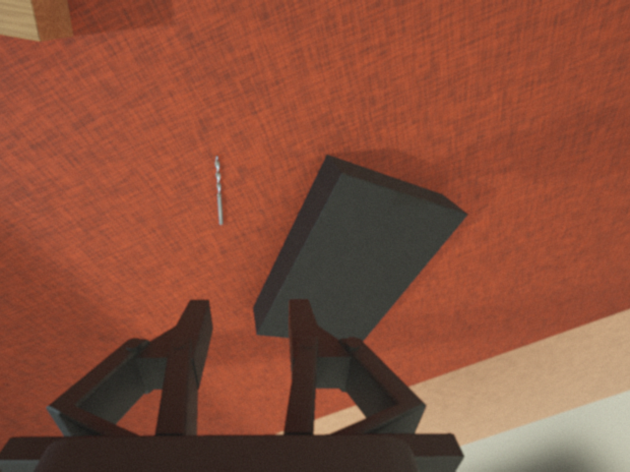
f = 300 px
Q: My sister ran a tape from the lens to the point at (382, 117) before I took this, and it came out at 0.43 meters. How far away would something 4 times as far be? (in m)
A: 1.72 meters
